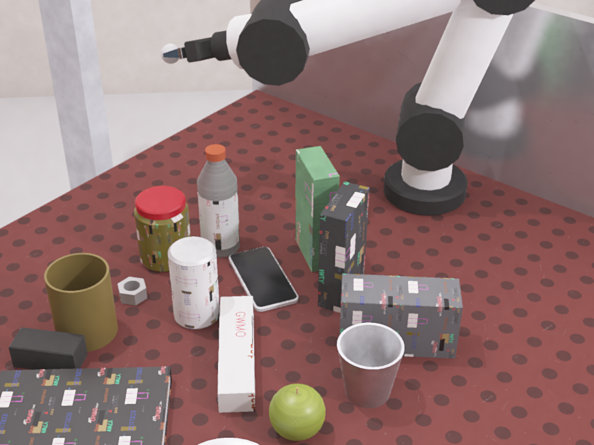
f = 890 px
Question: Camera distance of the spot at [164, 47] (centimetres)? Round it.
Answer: 148 cm.

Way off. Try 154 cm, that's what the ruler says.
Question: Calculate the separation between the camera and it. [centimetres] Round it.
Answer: 154 cm.

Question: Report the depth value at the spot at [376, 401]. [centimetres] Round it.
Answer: 119 cm.

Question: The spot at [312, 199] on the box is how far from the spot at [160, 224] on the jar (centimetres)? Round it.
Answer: 24 cm.

